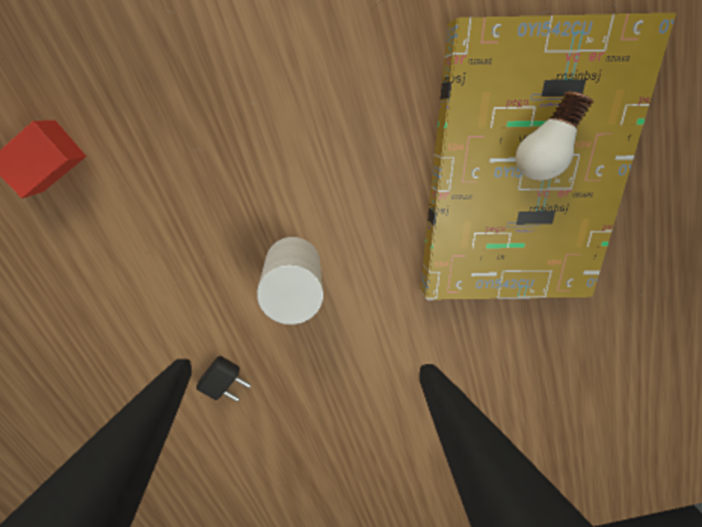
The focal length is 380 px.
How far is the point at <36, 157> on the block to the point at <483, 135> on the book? Roughly 294 mm in a straight line.
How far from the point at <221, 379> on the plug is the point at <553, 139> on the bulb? roughly 298 mm
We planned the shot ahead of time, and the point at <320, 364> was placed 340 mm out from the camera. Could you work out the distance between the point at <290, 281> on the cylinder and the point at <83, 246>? Straight line: 175 mm.
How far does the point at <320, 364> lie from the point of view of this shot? 340 mm, going by the figure you gave.
